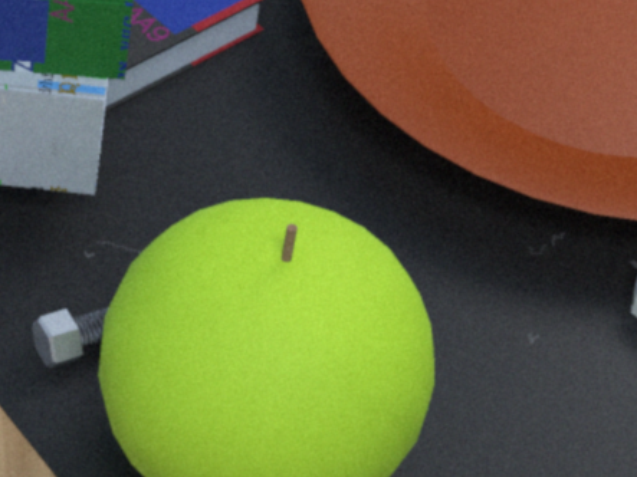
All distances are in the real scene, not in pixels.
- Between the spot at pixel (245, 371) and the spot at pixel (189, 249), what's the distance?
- Roughly 3.5 centimeters
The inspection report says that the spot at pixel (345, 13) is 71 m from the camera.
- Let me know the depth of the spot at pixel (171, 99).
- Roughly 69.9 centimeters
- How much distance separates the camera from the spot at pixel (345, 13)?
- That 71 m doesn't fit this picture. I'd estimate 71 centimeters.
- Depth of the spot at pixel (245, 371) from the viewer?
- Roughly 54.7 centimeters
